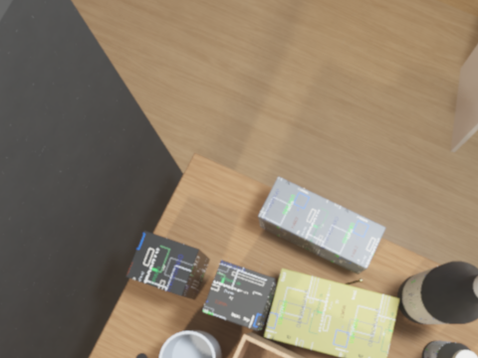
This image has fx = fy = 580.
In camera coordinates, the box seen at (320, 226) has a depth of 31.5 inches.
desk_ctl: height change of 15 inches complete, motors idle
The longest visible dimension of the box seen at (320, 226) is 6.5 inches.
